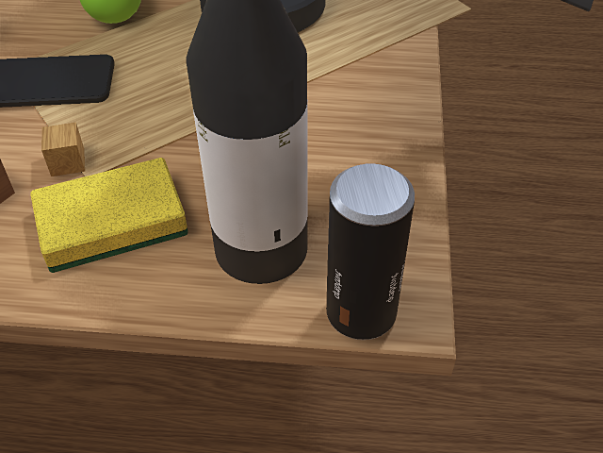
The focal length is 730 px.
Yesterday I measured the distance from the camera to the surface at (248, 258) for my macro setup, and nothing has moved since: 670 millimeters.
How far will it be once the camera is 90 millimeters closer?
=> 580 millimeters
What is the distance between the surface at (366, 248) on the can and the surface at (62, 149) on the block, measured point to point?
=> about 382 millimeters
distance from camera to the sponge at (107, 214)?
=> about 716 millimeters
